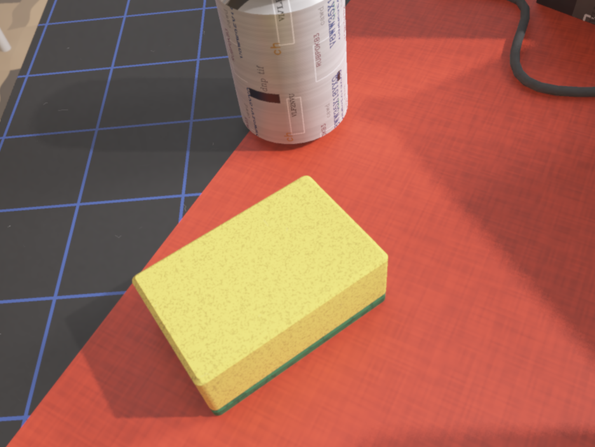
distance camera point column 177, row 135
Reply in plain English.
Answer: Along the camera's viewing axis, point column 177, row 135 is 34.8 centimetres out.
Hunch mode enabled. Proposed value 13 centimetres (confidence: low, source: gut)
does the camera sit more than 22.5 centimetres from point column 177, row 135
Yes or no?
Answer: Yes.
